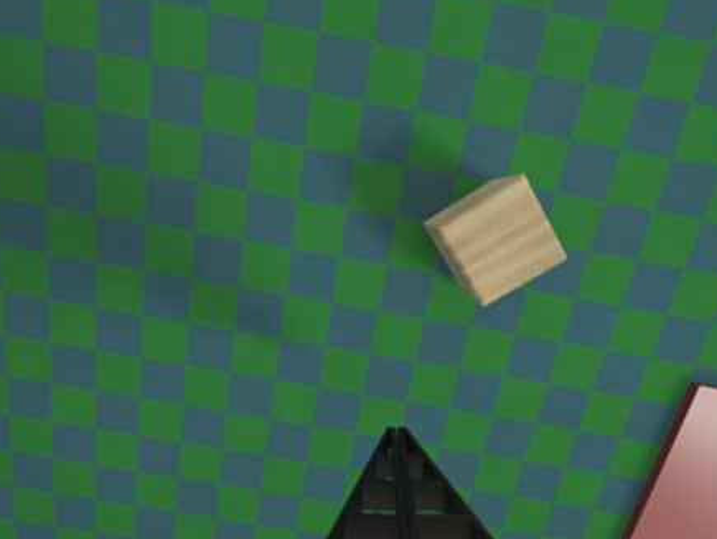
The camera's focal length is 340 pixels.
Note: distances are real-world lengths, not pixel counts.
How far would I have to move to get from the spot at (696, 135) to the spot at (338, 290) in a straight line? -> Approx. 15.1 cm
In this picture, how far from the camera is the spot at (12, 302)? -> Approx. 15.3 cm
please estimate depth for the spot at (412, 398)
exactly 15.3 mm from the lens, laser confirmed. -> Roughly 15.3 cm. The 15.3 mm figure must have the wrong number or unit.
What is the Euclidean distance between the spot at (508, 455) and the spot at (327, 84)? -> Approx. 17.9 cm
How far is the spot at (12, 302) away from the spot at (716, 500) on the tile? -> Approx. 33.1 cm
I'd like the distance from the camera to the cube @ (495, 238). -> Approx. 10.7 cm
